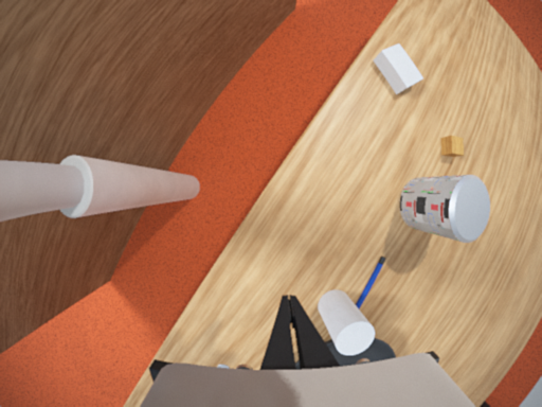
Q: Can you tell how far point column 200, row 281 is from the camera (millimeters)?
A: approx. 909 millimetres
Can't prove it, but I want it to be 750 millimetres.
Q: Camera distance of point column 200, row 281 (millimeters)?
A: approx. 909 millimetres
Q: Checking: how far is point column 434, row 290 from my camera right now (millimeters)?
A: approx. 318 millimetres
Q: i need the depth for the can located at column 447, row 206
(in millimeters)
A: approx. 204 millimetres
